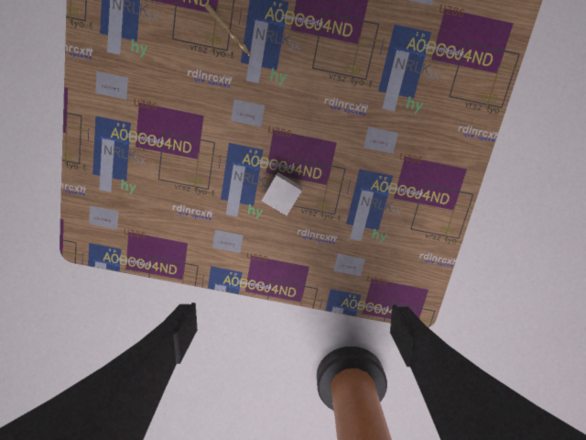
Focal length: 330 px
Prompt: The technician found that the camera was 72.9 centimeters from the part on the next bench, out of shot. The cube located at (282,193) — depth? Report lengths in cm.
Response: 34.8 centimeters

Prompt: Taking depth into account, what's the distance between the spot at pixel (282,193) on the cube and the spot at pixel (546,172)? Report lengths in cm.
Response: 29.9 centimeters

